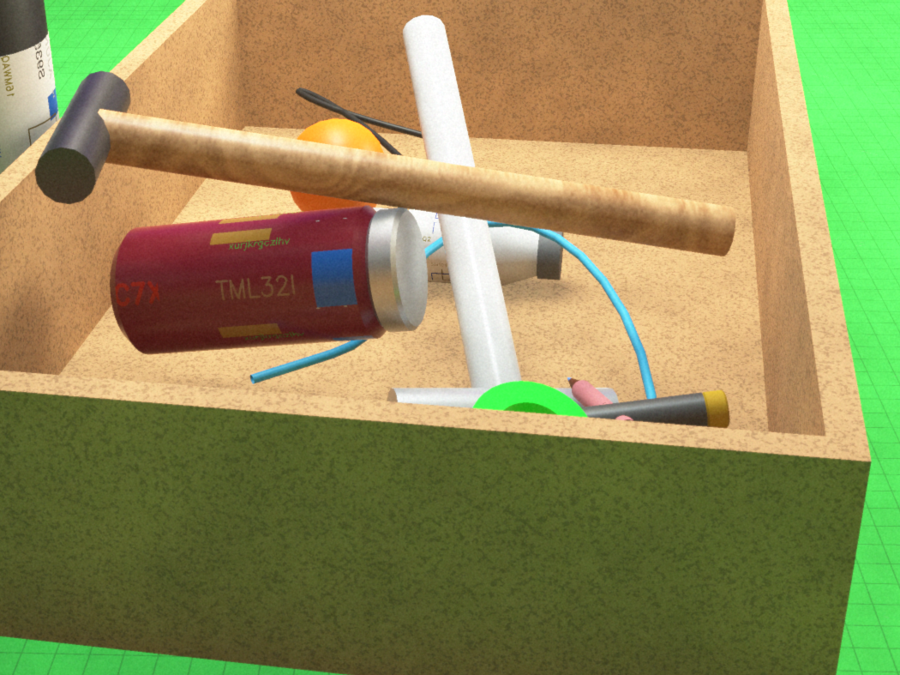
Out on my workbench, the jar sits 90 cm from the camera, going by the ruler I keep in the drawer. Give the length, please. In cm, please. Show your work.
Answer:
Depth = 90.0 cm (given)
Opposite edges: (110, 297), (426, 266)
Size in pixels = sqrt((426 - 110)^2 + (297 - 266)^2) = 318 px
Focal length: about 1490 px
Real size = depth * size in pixels / focal length = 90.0 * 318 / 1490 = 19.2 cm
